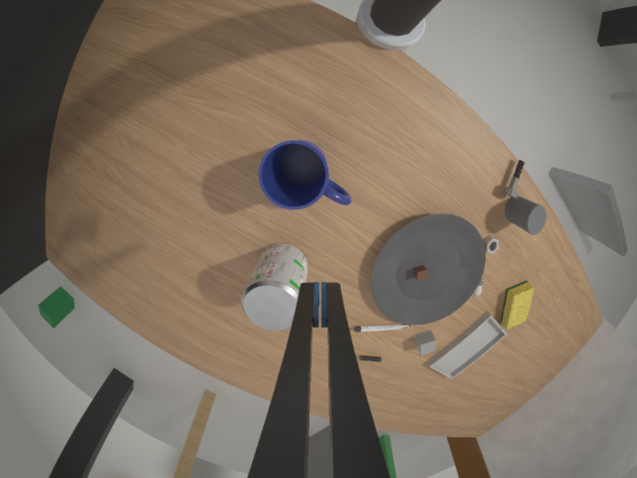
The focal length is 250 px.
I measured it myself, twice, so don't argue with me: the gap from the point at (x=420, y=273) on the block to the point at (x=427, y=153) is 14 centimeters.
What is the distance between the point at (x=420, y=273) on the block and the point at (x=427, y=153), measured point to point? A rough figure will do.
14 centimeters
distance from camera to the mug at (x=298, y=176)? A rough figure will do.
approx. 26 centimeters
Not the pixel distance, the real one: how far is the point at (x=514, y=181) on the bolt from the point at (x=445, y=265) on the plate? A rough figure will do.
approx. 14 centimeters
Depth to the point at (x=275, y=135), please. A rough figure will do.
approx. 25 centimeters
